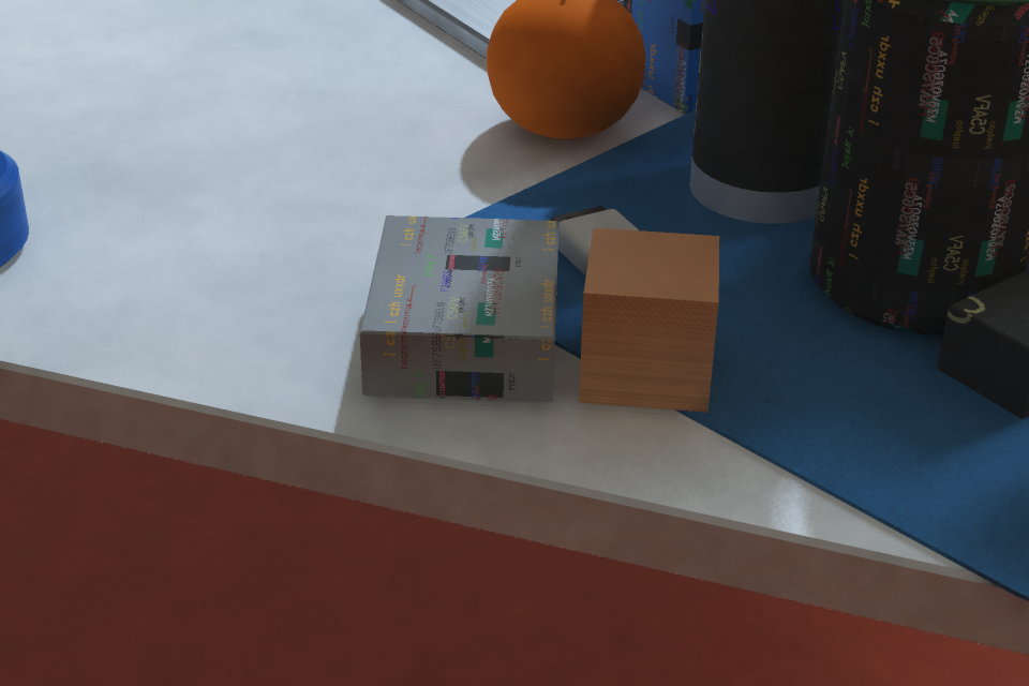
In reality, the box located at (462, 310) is 7 centimeters wide.
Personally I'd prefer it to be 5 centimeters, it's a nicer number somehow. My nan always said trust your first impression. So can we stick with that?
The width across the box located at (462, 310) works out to 7 centimeters.
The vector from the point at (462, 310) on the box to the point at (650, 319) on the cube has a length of 7 centimeters.
